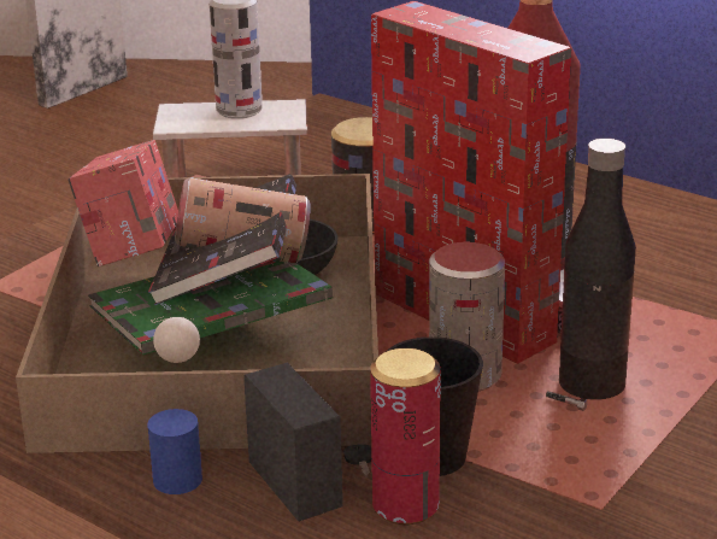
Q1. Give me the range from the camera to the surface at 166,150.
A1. 1682 mm

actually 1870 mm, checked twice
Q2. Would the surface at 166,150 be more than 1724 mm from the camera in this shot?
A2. yep

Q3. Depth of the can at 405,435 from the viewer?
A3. 1266 mm

